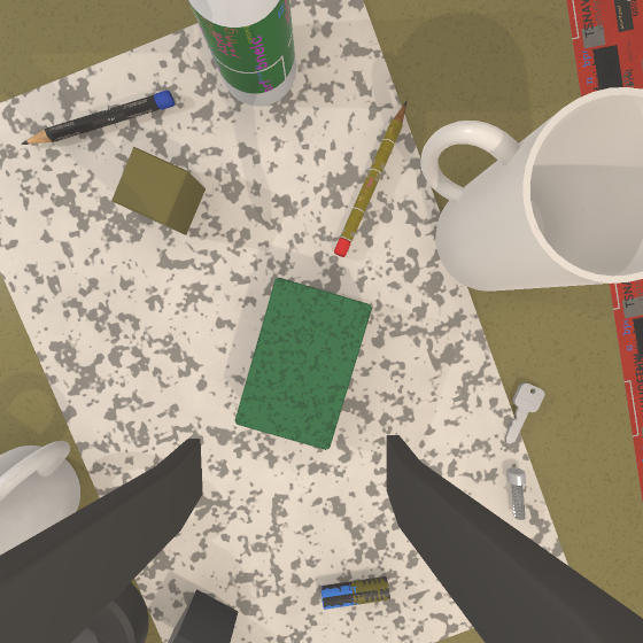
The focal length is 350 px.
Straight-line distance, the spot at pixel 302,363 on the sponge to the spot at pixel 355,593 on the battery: 178 millimeters.
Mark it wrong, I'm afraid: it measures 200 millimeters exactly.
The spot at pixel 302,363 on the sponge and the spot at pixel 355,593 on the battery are 200 millimeters apart.
